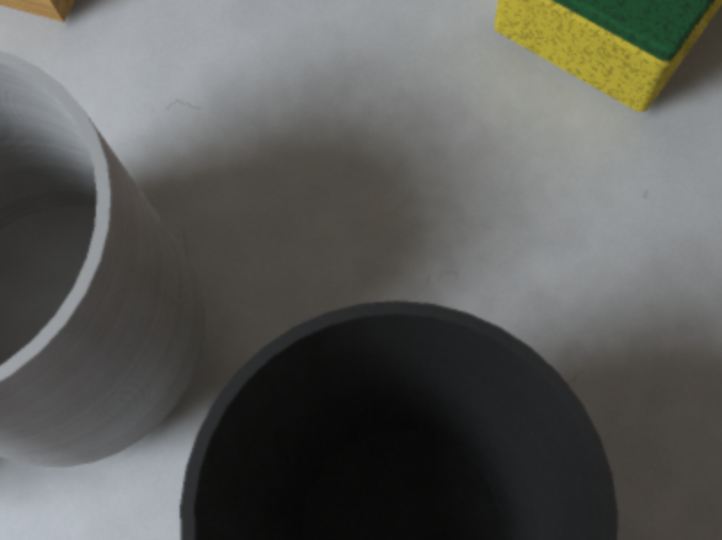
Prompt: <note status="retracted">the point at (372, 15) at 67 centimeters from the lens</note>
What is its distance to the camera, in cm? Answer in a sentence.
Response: Measured from the camera, the point at (372, 15) is 32 centimeters away.

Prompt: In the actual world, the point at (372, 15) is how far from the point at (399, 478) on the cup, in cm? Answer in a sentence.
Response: The vector from the point at (399, 478) on the cup to the point at (372, 15) has a length of 16 centimeters.

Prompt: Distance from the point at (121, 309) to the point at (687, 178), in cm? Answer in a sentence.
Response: Measured in 3D, the distance from the point at (687, 178) to the point at (121, 309) is 18 centimeters.

